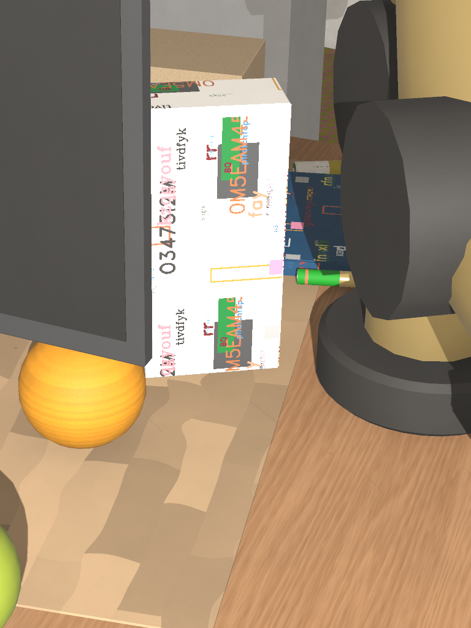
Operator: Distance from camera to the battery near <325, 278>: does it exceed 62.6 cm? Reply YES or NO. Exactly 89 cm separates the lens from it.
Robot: YES.
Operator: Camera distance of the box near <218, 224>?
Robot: Depth: 75.3 cm.
